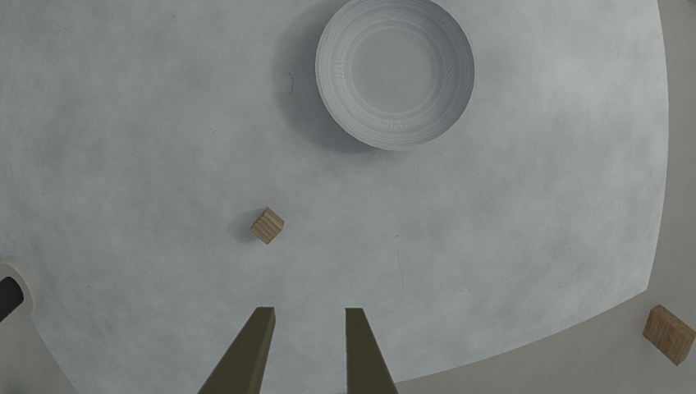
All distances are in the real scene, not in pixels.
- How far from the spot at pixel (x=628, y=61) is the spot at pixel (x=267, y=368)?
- around 23.1 inches
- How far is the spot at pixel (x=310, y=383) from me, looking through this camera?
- around 15.1 inches
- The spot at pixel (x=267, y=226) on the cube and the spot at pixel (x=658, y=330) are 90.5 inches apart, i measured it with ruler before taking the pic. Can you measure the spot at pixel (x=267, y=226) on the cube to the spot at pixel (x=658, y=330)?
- 90.5 inches
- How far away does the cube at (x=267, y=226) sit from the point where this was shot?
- around 11.7 inches
